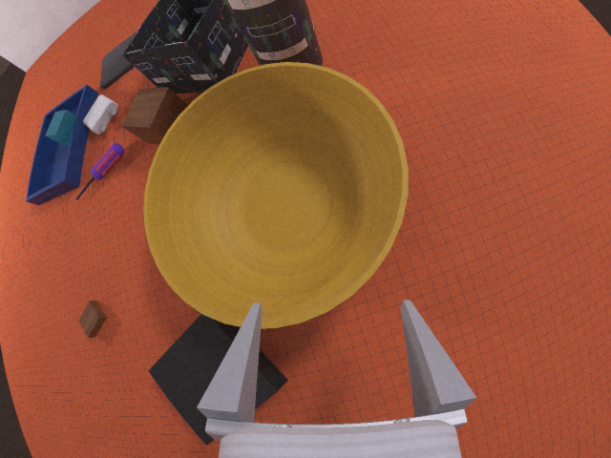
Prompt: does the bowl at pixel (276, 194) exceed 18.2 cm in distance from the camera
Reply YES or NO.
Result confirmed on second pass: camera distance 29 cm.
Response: YES.

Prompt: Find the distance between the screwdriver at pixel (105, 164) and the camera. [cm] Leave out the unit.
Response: 34.4

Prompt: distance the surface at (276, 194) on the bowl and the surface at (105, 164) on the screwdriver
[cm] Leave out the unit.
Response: 25.8

